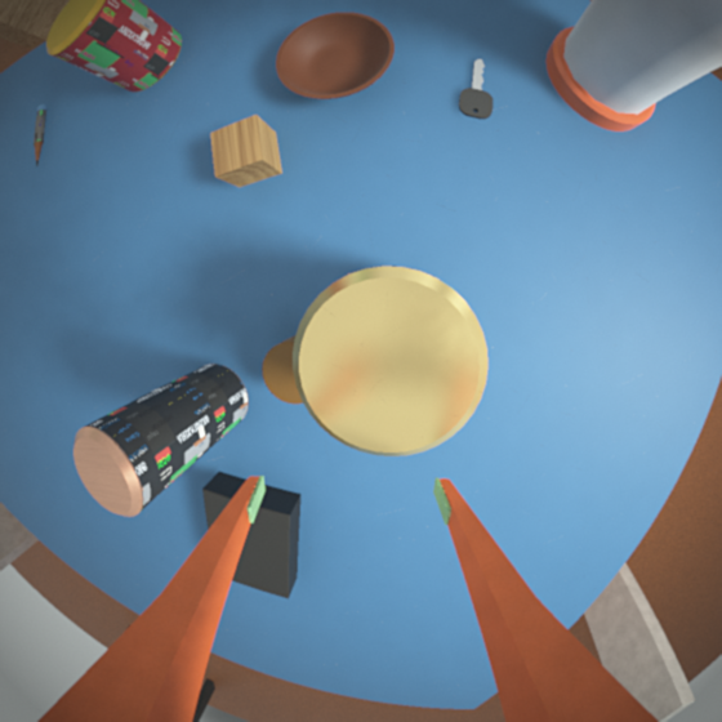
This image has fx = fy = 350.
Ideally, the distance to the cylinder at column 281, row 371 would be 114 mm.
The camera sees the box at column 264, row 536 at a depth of 254 mm.
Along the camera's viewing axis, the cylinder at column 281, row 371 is 217 mm out.
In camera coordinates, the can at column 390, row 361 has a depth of 122 mm.
